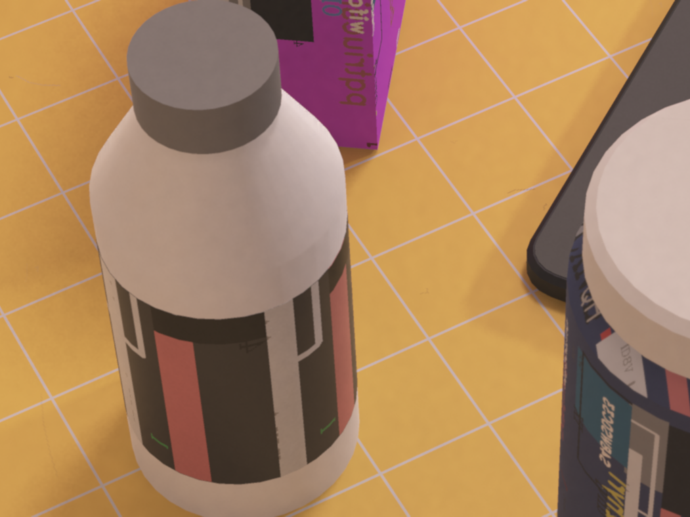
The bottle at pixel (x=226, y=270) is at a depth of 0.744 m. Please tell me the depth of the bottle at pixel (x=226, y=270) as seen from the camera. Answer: 0.744 m
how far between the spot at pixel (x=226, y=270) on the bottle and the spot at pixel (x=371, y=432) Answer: 0.132 m
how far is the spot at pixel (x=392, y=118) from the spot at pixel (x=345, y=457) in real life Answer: 0.15 m
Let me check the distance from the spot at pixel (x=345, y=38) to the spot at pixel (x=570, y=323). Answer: 0.251 m
